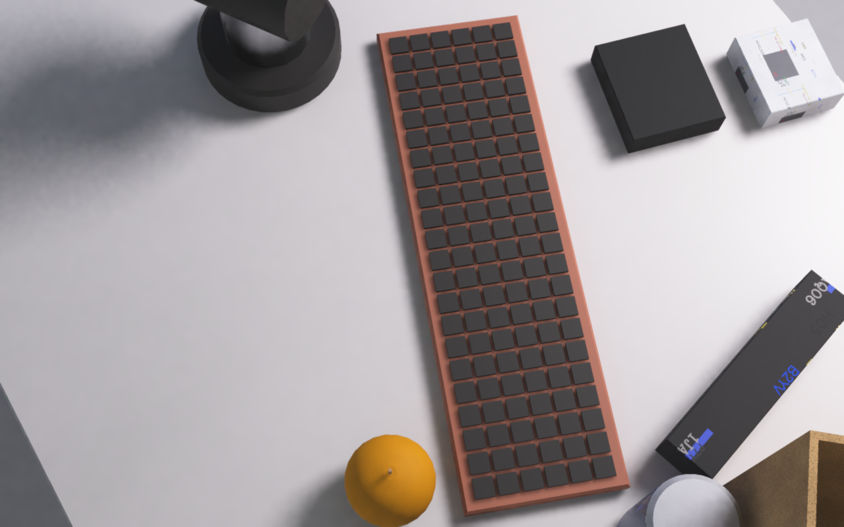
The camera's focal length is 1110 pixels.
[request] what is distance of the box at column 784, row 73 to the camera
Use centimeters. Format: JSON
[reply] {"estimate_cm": 97.8}
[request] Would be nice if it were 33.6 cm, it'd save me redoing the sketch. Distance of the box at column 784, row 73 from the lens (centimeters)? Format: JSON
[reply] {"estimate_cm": 97.8}
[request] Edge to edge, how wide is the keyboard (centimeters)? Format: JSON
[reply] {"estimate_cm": 13}
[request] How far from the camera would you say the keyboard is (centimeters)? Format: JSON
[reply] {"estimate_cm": 91.6}
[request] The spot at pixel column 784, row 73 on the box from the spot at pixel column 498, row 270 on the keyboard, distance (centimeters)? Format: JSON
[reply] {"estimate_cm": 31.6}
